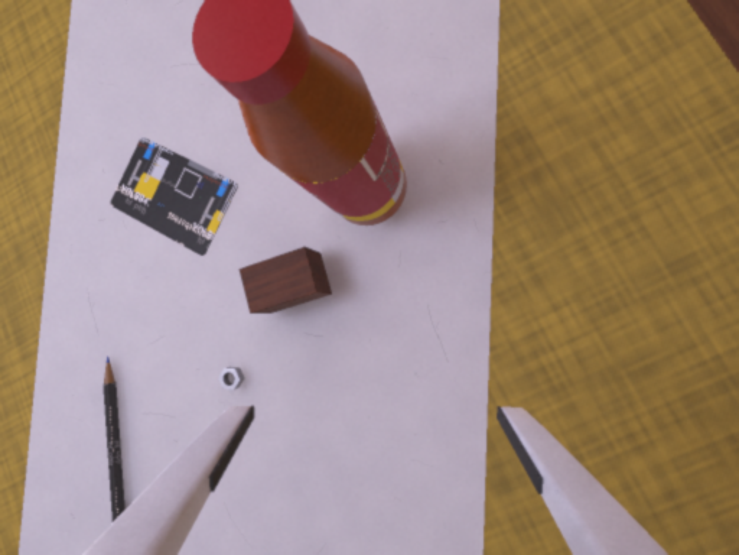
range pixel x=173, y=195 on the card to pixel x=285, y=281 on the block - 116 mm
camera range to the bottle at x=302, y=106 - 134 mm
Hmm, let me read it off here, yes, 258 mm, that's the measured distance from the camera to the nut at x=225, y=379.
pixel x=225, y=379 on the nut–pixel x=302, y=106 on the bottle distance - 184 mm
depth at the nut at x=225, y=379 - 258 mm
